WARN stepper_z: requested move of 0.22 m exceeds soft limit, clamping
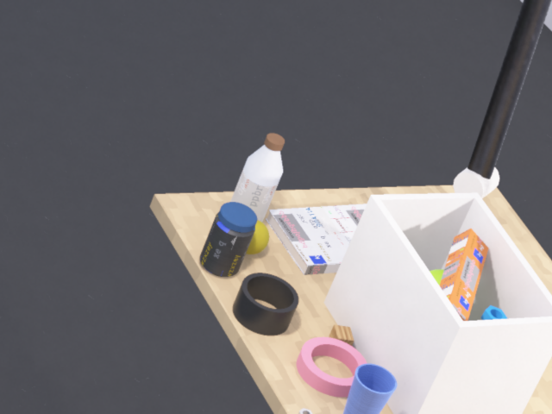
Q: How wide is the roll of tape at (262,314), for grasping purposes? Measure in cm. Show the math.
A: Distance from the camera ≈ 363.1 cm
Opposite edges: (238, 292), (292, 315)
Apparent span = √((292 − 238)² + (315 − 292)²) = 59 px
Focal length ≈ 2380 px
Real span = distance from the camera × apparent span ÷ focal length = 363.1 × 59 ÷ 2380 = 9.0 cm
